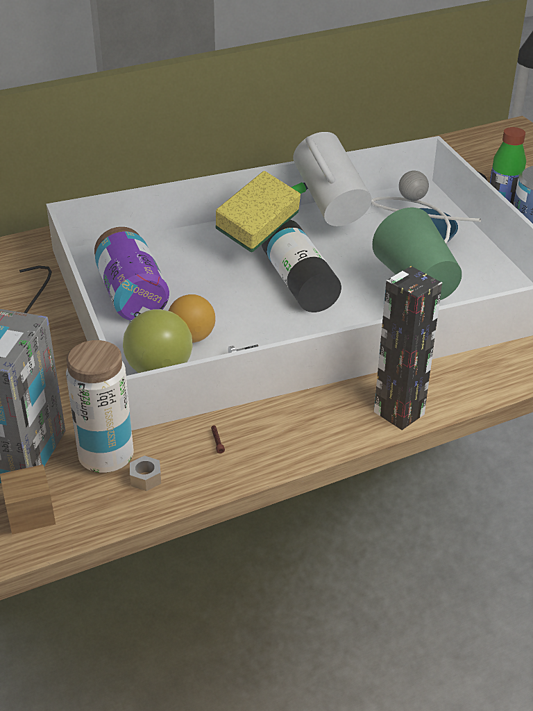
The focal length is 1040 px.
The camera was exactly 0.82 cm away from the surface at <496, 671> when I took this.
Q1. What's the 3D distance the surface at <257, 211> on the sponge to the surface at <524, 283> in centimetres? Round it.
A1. 37 cm.

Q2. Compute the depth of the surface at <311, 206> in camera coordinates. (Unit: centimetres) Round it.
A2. 156 cm.

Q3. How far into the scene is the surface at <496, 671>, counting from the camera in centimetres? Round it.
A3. Roughly 183 cm. The 0.82 cm figure must have the wrong number or unit.

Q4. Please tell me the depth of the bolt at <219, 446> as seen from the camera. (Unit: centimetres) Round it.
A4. 115 cm.

